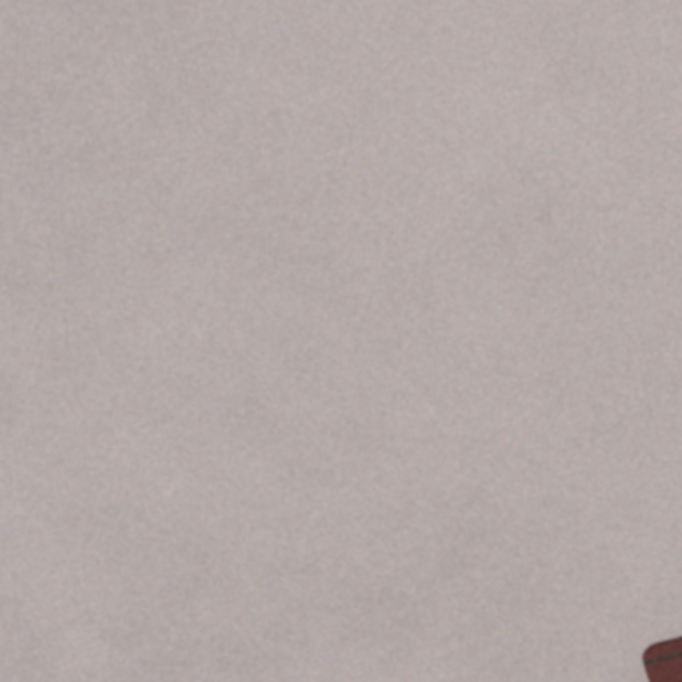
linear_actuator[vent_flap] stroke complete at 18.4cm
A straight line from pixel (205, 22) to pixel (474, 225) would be 5cm long.
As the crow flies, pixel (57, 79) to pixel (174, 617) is 9.5cm.
